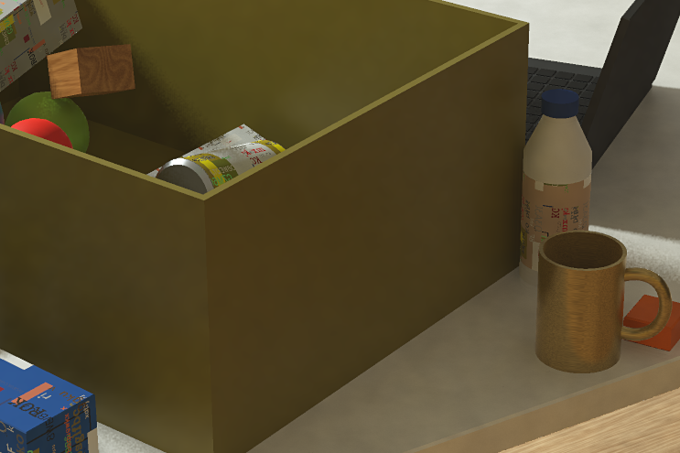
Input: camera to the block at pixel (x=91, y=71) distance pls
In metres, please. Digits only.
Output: 1.89
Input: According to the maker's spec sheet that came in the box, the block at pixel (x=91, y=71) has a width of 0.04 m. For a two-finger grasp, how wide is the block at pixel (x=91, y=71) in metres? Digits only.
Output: 0.04
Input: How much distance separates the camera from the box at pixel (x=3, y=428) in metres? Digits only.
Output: 1.42
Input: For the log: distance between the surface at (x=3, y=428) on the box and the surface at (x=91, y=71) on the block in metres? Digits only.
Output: 0.49
